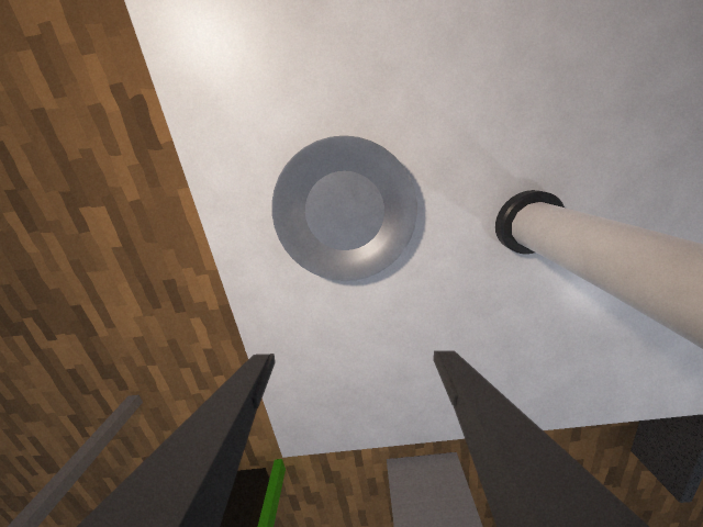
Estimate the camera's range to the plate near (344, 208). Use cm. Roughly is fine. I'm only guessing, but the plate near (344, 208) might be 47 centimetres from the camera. 40 centimetres.
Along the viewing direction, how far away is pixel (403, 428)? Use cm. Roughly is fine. 57 centimetres.
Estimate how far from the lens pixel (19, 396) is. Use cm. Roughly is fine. 143 centimetres.
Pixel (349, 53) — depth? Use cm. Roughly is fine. 34 centimetres.
